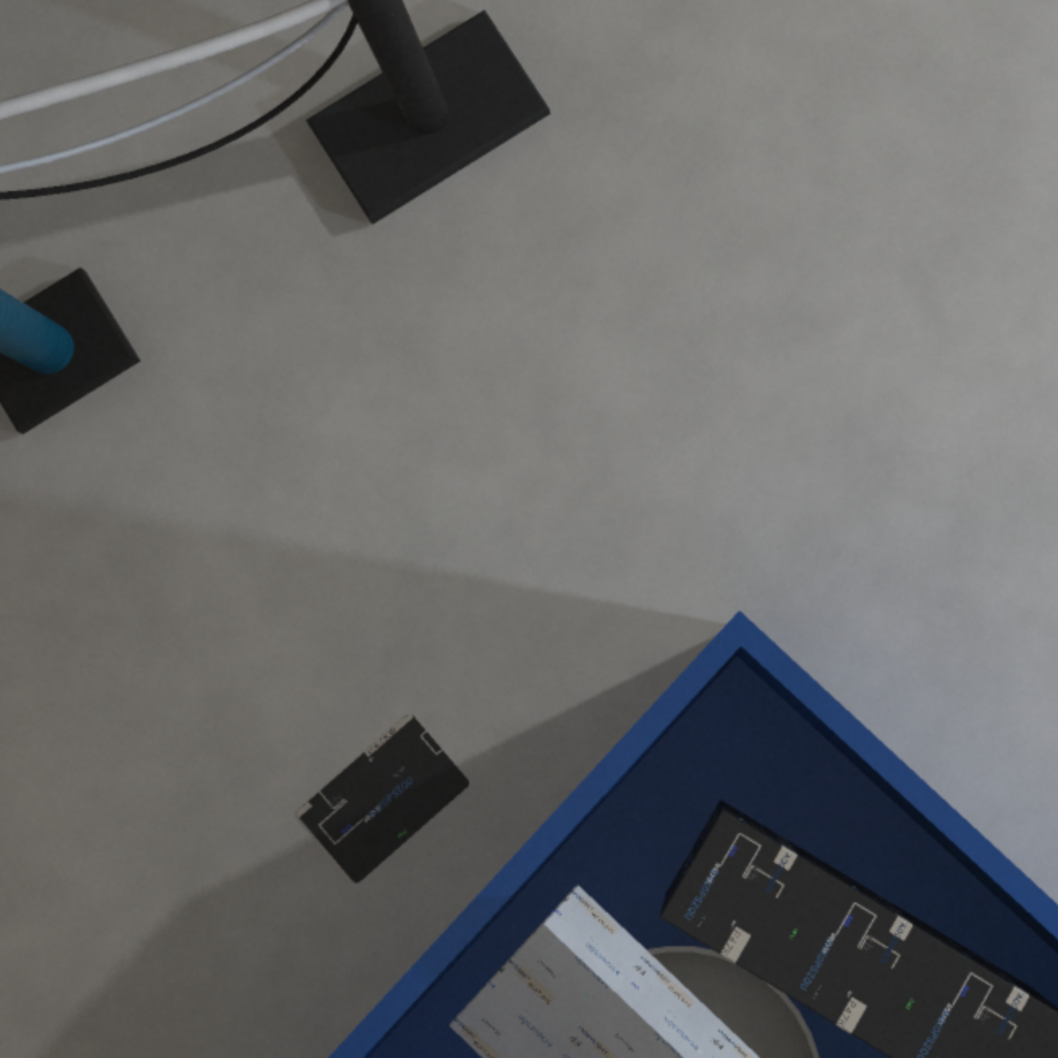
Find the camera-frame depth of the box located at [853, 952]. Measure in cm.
109.6
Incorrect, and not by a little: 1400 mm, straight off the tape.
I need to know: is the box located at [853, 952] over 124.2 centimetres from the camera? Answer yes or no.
yes
